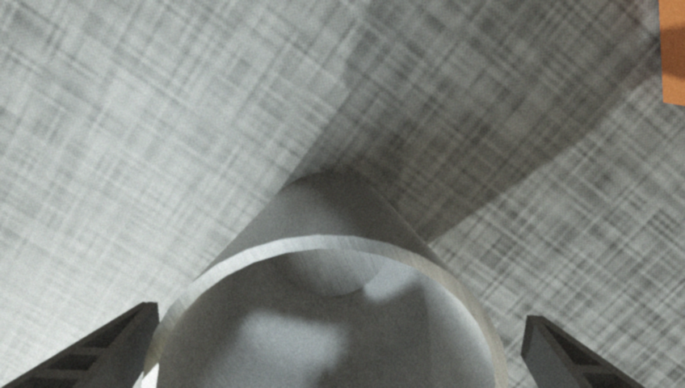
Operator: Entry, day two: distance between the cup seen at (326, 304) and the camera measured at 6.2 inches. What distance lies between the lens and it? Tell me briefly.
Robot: The z-distance from the camera to the cup seen at (326, 304) is 6.2 inches.
